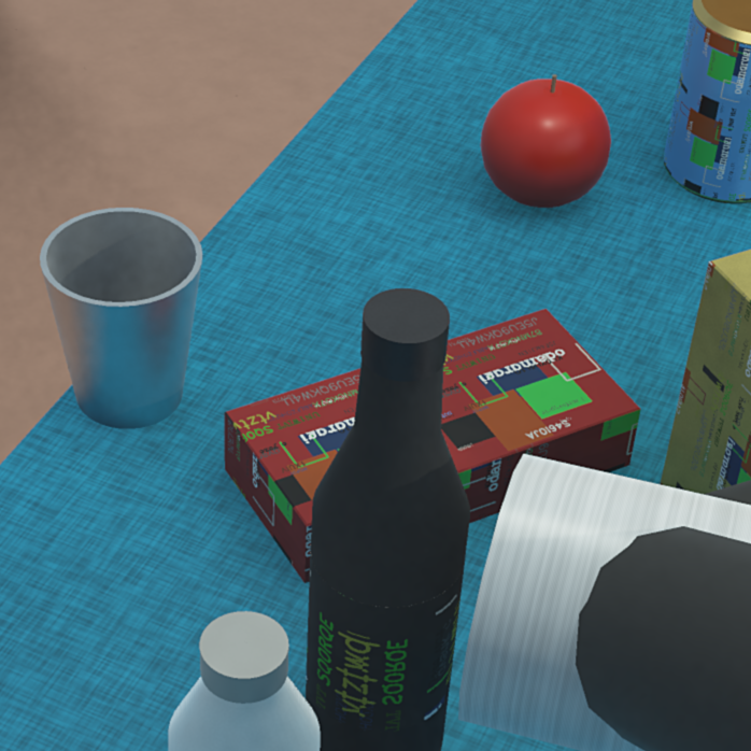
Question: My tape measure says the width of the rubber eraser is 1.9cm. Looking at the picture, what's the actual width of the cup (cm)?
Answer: 6.8 centimetres

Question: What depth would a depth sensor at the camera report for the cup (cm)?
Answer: 89 centimetres

